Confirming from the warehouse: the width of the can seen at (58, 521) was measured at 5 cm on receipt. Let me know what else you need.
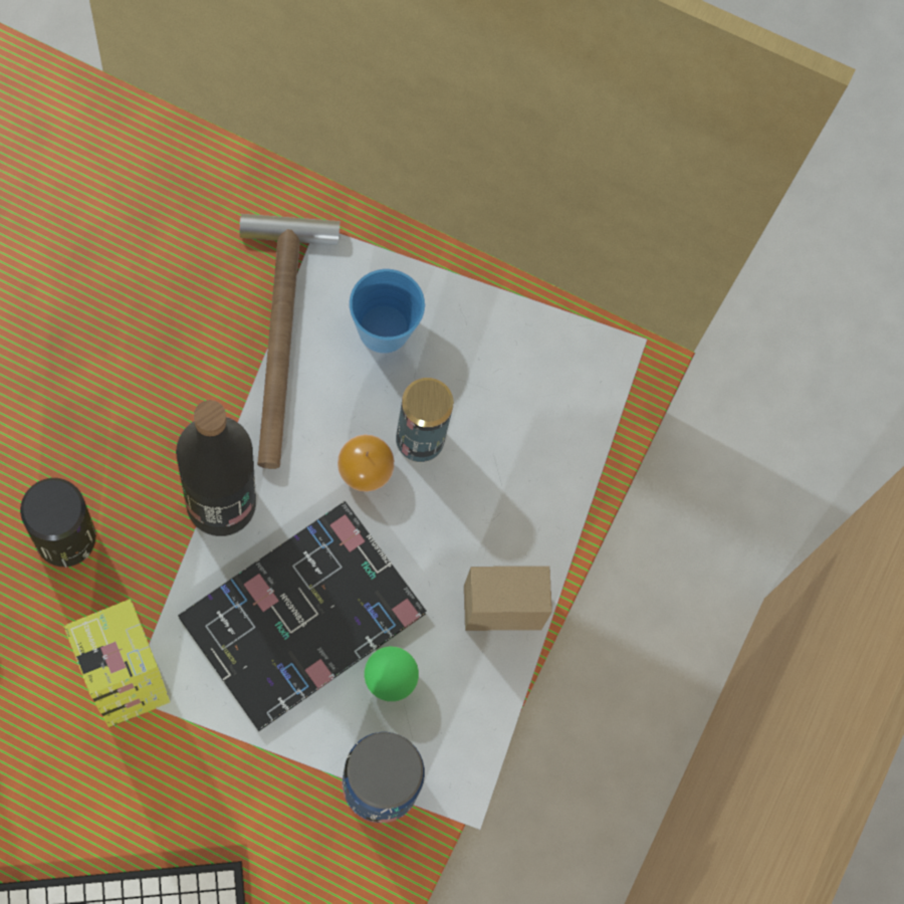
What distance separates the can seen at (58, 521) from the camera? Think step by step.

True span: about 5.0 cm (as stated)
Edges: (30, 536), (86, 508)
Apparent span = sqrt((86 - 30)^2 + (536 - 508)^2) = 63 px
Focal length: about 1950 px
Distance from the camera = focal length * true span / apparent span = 1950 * 5.0 / 63 = 154.8 cm
